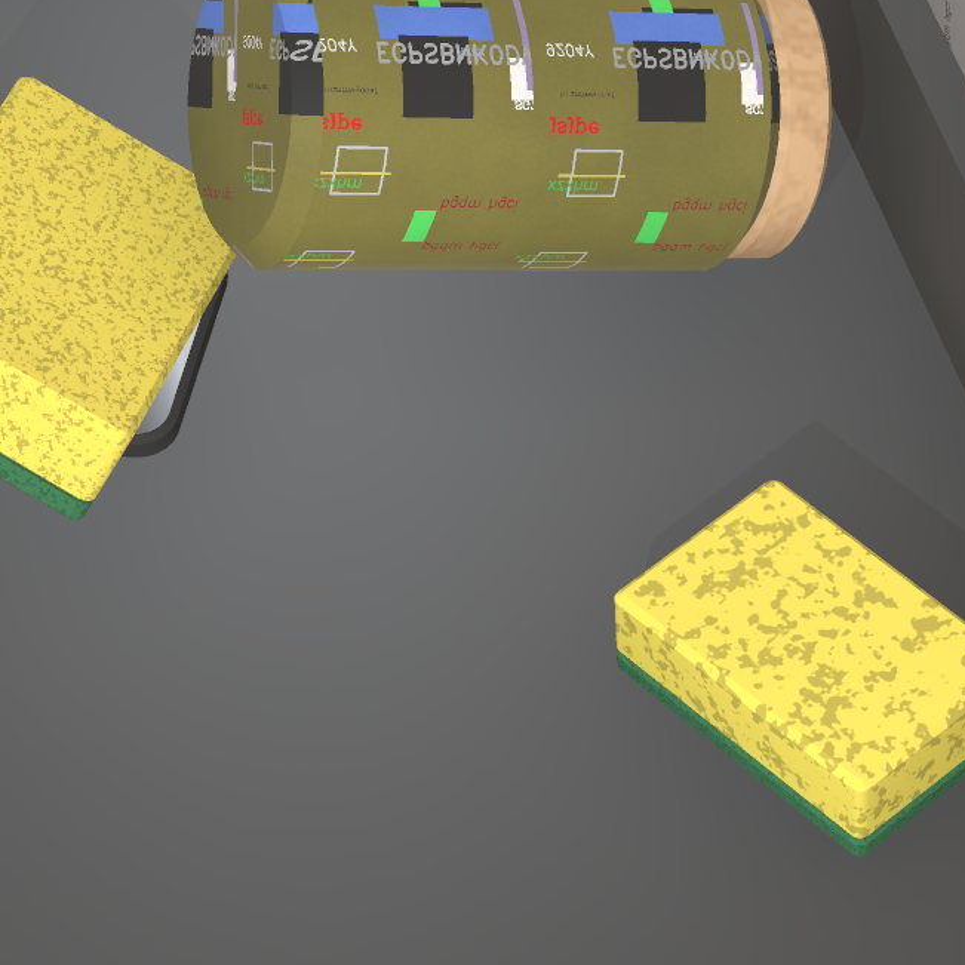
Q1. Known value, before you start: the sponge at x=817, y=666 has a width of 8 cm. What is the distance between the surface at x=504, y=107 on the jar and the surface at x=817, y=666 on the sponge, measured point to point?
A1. 21 cm

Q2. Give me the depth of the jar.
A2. 181 cm

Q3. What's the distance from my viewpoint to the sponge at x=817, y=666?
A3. 176 cm

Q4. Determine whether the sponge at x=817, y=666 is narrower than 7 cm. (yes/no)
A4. no

